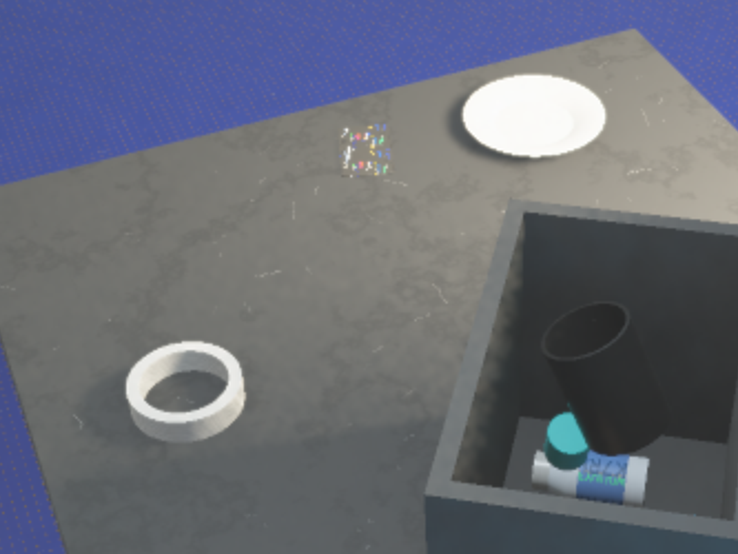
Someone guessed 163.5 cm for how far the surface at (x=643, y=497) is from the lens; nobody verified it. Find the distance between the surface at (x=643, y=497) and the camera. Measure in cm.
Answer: Approx. 116.8 cm.
